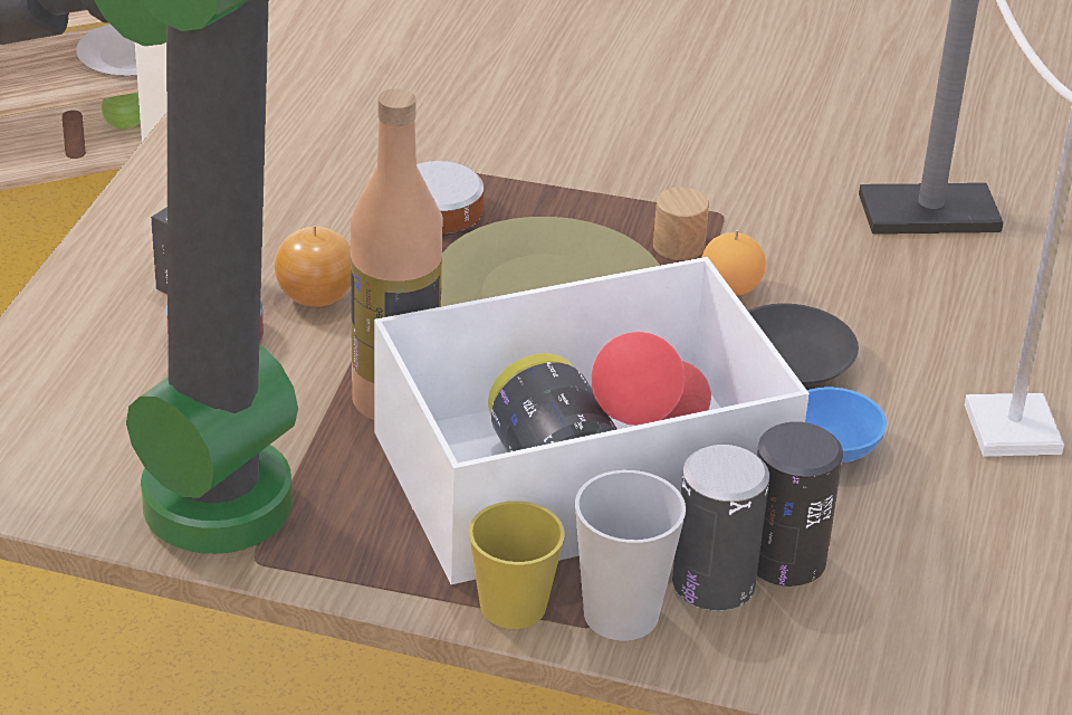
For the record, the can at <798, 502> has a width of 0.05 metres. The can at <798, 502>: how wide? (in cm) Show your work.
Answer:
Real span ≈ 5.0 cm (as stated)
Answer: 5.0 cm
